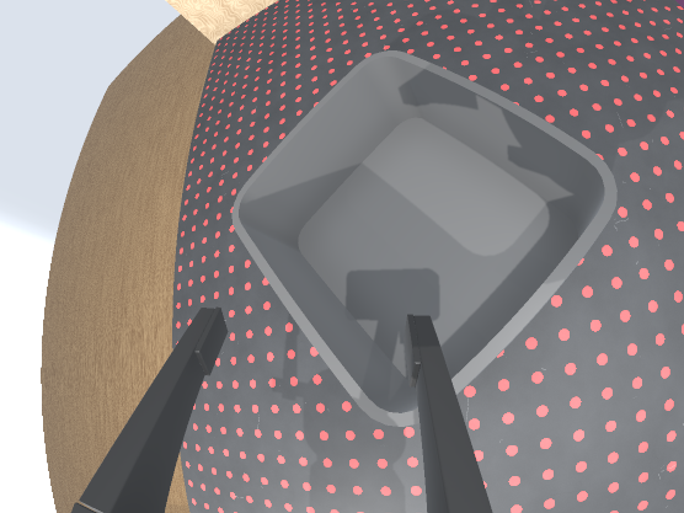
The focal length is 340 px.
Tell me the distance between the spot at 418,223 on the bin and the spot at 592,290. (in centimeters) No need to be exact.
Just about 15 cm.
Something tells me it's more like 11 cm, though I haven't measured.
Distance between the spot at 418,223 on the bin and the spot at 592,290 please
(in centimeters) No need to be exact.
Estimated: 15 cm.
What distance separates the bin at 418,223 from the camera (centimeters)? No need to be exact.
Approximately 27 cm.
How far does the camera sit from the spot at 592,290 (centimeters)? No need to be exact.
The camera is 19 cm from the spot at 592,290.
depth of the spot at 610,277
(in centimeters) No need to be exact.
Around 19 cm.
